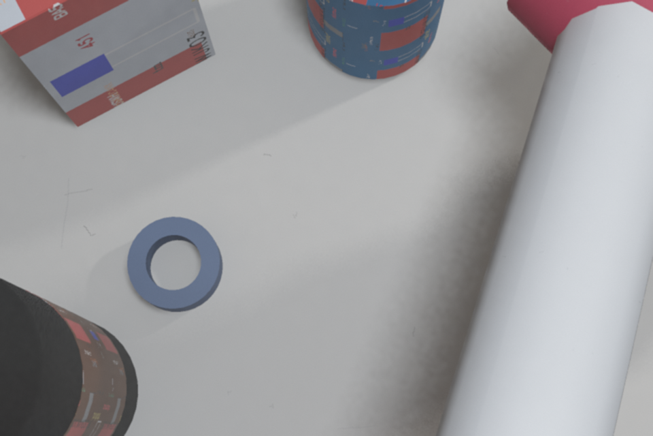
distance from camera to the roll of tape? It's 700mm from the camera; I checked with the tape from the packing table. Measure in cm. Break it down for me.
Depth: about 70.0 cm (given)
No estimate is needed, so the answer is 70.0 cm.
